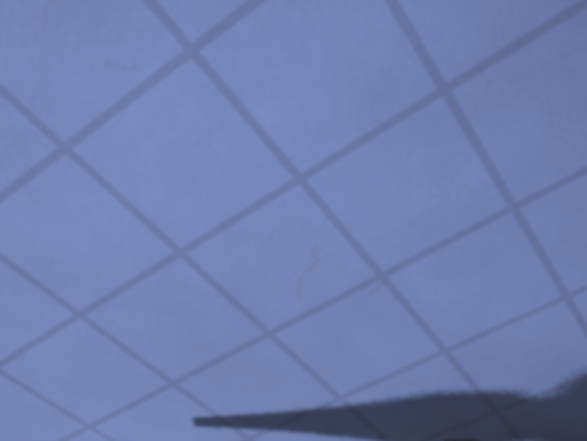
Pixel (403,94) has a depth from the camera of 8.7 cm.
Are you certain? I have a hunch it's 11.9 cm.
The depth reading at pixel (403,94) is 8.7 cm.
